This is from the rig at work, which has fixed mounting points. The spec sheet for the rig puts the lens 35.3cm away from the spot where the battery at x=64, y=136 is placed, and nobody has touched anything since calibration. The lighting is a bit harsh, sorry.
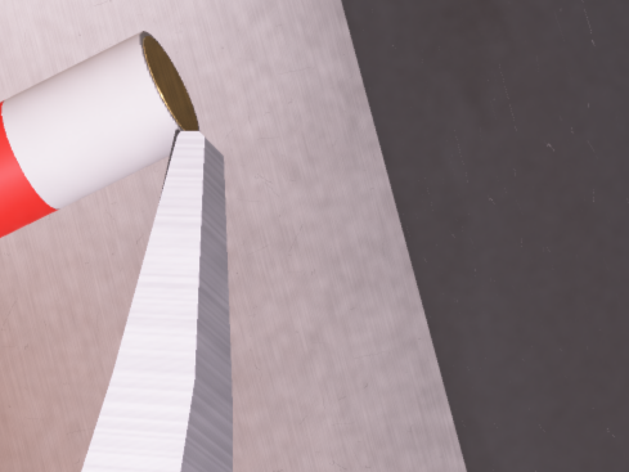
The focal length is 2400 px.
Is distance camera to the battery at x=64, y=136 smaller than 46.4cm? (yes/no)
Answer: Yes.
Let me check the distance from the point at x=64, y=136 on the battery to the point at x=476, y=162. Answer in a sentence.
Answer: It comes to 44.2cm.
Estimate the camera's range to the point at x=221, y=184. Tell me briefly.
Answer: 35.2cm.
